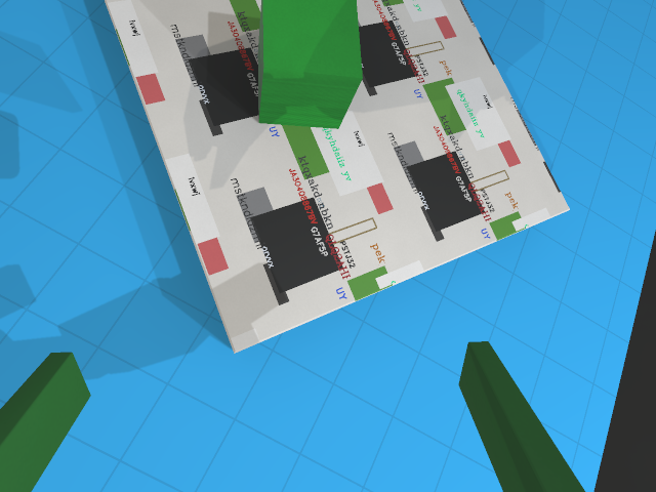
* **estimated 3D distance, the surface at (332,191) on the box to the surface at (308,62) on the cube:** 5.7 cm.
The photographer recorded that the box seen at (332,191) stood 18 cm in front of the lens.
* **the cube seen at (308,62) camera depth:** 14.8 cm.
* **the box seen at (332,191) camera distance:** 18 cm.
